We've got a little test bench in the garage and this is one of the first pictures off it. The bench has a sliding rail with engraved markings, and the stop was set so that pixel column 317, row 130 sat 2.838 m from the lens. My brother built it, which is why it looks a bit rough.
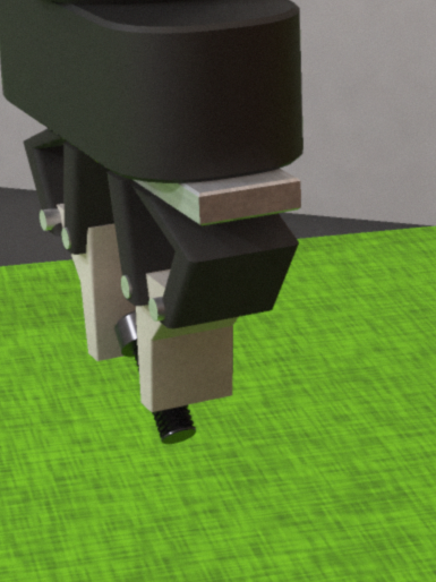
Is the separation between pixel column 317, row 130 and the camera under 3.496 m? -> Yes.
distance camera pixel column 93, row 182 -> 0.283 m.
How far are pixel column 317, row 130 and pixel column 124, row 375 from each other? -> 2.267 m.
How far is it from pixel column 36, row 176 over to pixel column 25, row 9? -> 0.037 m.
